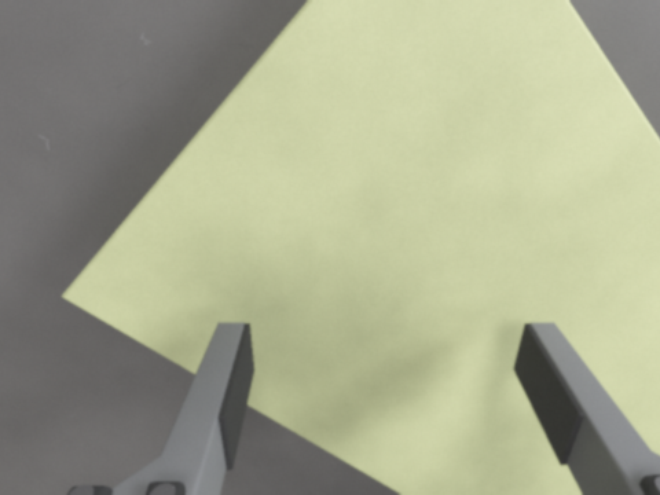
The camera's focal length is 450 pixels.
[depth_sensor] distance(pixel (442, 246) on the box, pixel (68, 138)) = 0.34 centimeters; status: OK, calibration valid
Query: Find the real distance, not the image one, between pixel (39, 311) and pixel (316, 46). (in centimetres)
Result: 15.1 centimeters
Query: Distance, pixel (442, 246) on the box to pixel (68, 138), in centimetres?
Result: About 12.6 centimeters, going by the photo. Is 0.34 centimeters a typo?
